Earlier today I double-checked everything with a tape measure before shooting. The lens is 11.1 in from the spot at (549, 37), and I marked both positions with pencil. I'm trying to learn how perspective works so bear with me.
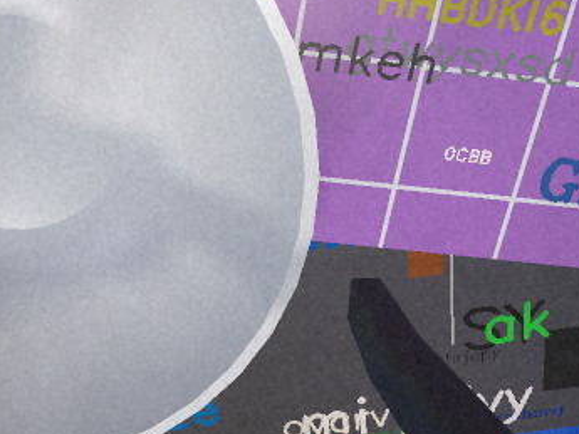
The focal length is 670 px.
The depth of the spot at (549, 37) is 11.1 in.
